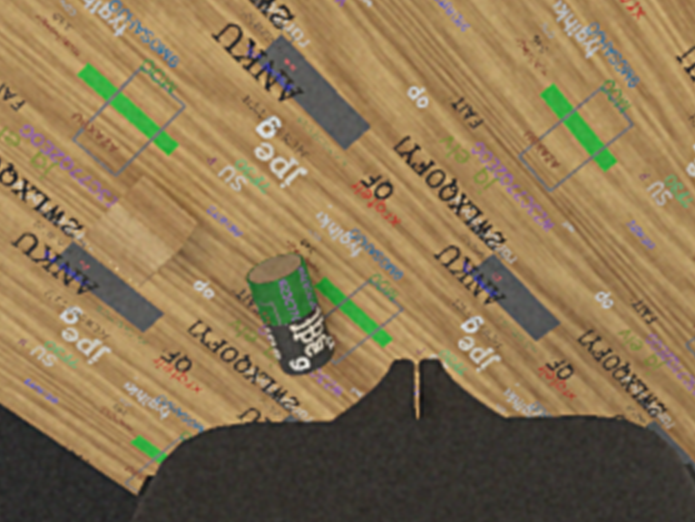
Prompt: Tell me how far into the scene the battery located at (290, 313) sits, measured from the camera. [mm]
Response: 351 mm

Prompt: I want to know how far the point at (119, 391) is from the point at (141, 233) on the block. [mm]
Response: 140 mm

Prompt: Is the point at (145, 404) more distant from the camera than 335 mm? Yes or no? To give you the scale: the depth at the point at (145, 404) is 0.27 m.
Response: no

